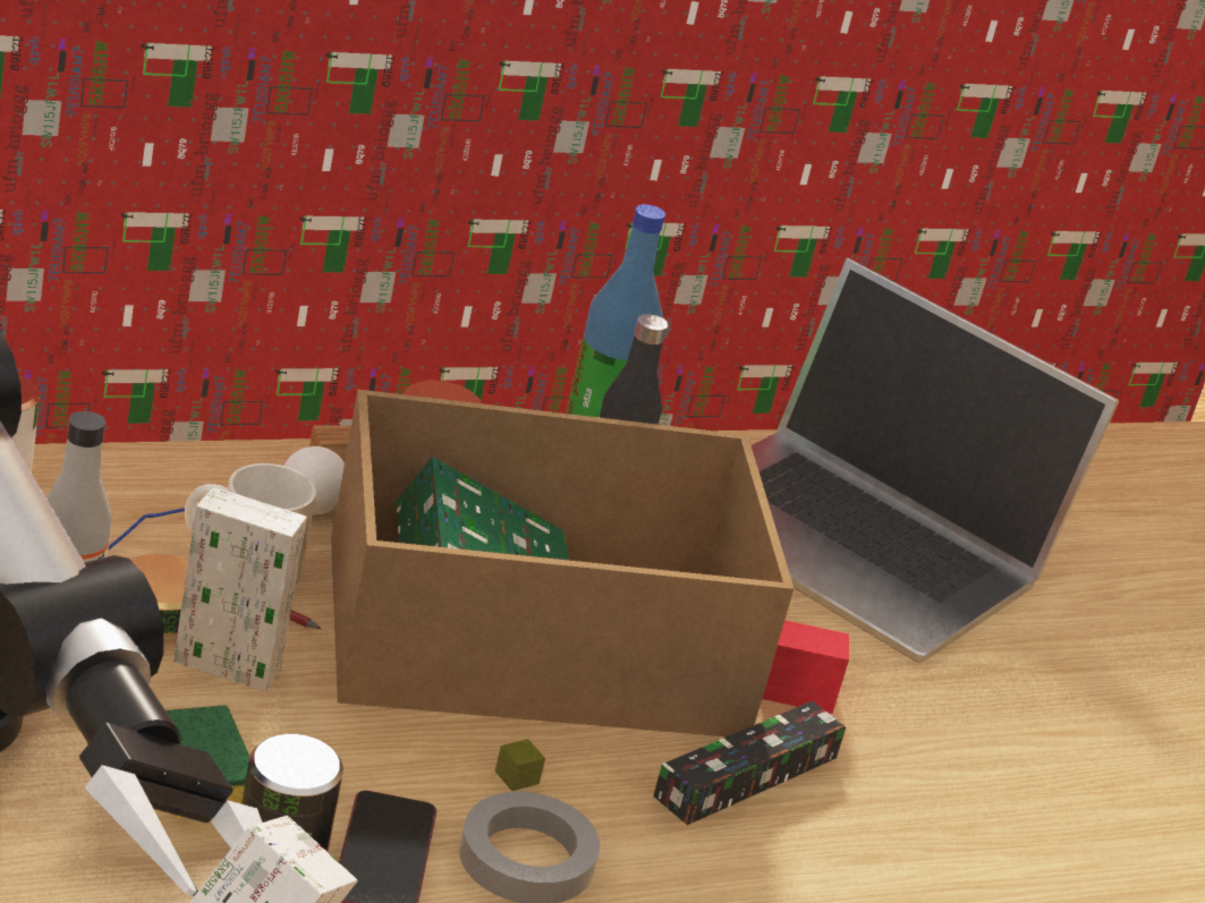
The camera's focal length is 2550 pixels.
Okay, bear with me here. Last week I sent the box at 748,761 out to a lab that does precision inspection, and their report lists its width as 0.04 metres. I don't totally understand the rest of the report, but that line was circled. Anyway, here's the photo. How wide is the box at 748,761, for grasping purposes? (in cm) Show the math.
Actual size = 4.0 cm (as stated)
So the width is 4.0 cm.
